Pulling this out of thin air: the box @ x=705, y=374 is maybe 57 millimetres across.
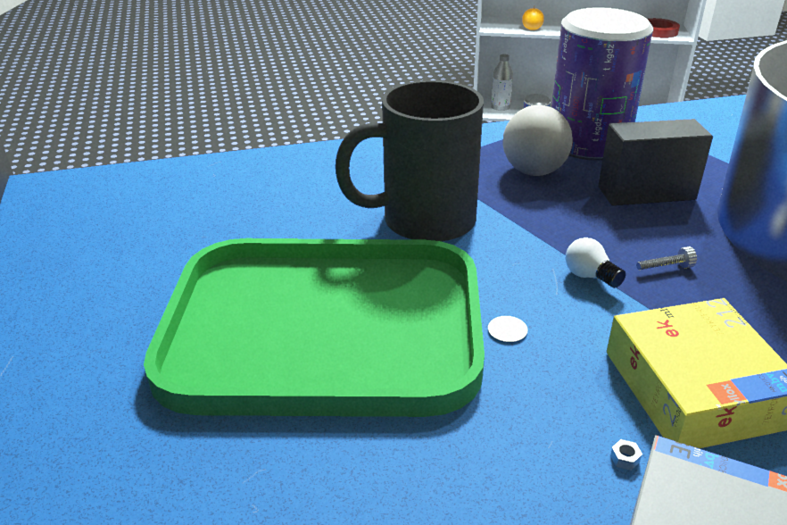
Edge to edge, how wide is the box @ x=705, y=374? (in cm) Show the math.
Distance ≈ 40.7 cm
Endpoints: (629, 386), (783, 361)
Apparent size = √((783 − 629)² + (386 − 361)²) = 156 px
Focal length ≈ 740 px
Real size = distance × apparent size / focal length = 40.7 × 156 / 740 = 8.6 cm
